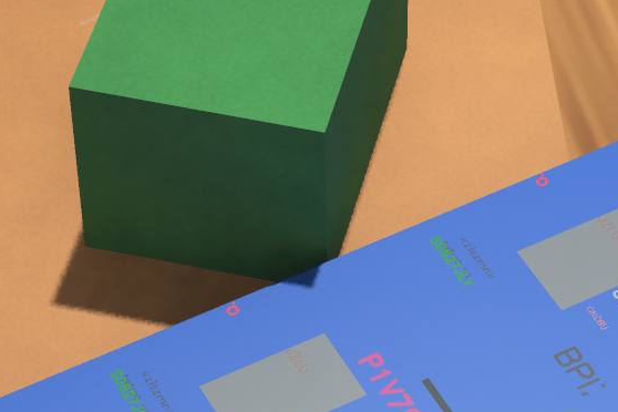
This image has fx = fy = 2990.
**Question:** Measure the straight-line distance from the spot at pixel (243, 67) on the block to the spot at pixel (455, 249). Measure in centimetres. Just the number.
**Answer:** 4.6

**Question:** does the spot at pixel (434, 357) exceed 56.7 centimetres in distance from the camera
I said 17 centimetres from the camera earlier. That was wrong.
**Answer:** No

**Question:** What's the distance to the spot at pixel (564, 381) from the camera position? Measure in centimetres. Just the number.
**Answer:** 46.5

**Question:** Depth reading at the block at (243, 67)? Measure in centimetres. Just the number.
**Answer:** 47.4

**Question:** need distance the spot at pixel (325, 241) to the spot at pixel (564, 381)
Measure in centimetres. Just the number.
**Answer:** 4.7

